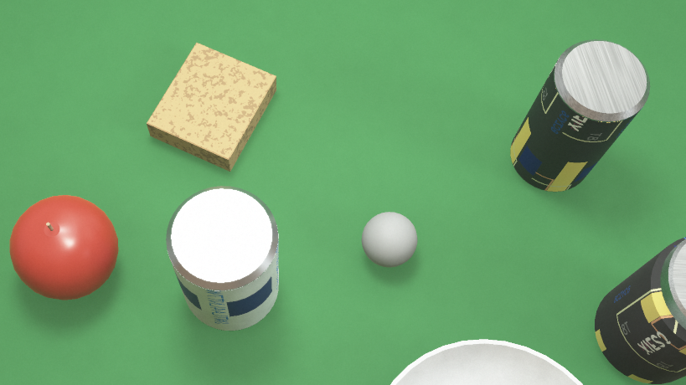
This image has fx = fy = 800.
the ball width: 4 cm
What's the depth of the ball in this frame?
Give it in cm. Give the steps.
Physical span = 4.0 cm (from the question)
Opposite edges: (362, 239), (416, 239)
Apparent span = 416 - 362 = 54 px
Distance = focal length · physical span / apparent span = 800 · 4.0 / 54 = 59.3 cm
